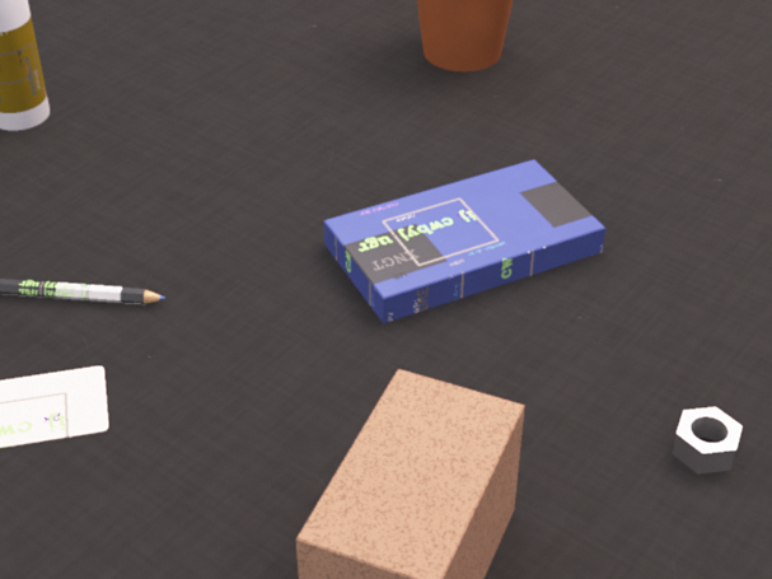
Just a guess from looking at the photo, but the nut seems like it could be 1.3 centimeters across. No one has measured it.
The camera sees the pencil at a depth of 78.4 centimeters.
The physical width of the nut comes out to 3.2 centimeters.
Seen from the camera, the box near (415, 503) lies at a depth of 56 centimeters.
